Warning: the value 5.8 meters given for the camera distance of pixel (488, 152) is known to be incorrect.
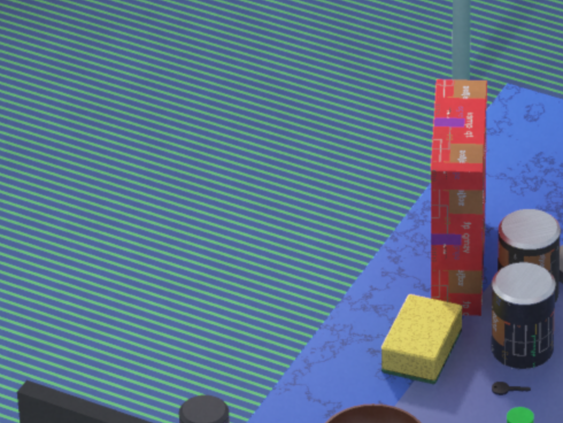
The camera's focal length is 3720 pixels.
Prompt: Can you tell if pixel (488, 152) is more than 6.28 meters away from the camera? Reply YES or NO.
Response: NO

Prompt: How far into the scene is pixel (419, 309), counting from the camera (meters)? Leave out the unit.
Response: 4.42

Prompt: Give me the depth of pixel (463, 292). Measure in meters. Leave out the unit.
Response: 4.45

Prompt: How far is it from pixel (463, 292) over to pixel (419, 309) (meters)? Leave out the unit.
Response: 0.06

